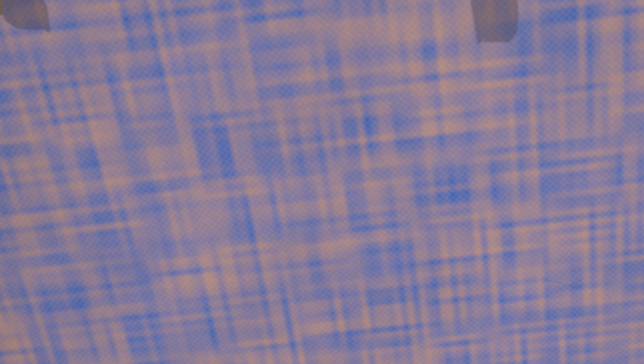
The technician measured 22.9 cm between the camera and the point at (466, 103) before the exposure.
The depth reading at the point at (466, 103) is 22.9 cm.
